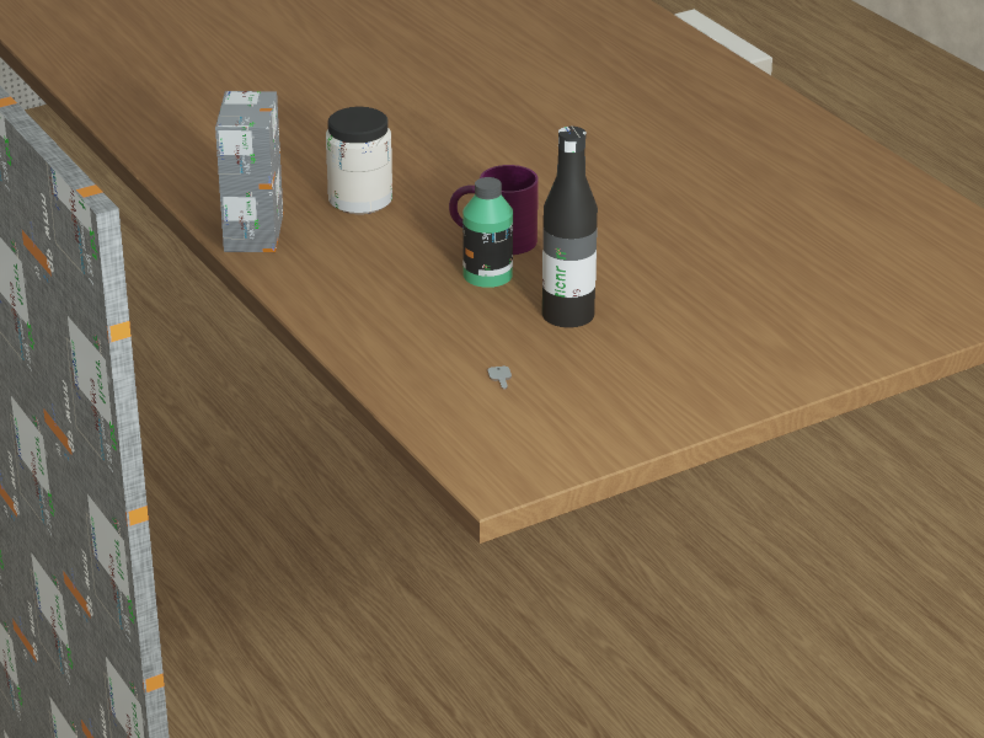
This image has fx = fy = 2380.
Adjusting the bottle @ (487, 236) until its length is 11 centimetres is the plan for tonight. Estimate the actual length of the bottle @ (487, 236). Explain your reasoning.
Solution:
Depth ≈ 273.6 cm
Endpoints: (487, 177), (487, 287)
Size in pixels = 287 - 177 = 110 px
True size = depth * size in pixels / focal length = 273.6 * 110 / 2380 = 12.6 cm
